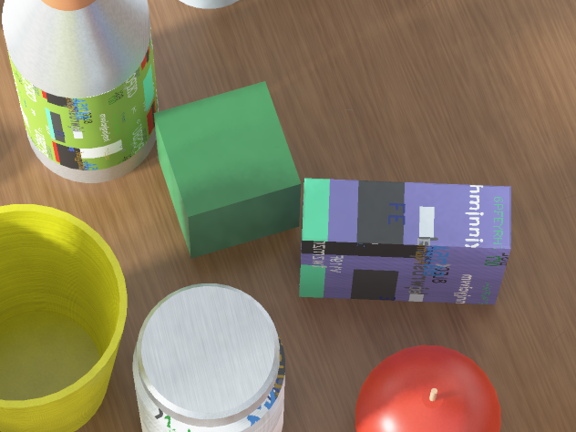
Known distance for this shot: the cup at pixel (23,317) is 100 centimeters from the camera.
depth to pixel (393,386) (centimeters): 94
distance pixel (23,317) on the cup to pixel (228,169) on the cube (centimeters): 11
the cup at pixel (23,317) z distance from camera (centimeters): 100
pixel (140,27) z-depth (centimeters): 93
